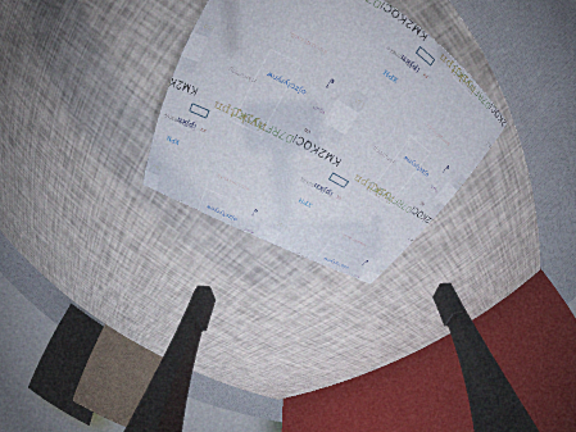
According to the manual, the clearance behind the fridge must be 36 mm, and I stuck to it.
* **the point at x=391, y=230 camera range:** 201 mm
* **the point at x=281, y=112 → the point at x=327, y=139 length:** 37 mm
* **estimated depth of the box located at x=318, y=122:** 157 mm
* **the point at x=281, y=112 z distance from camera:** 154 mm
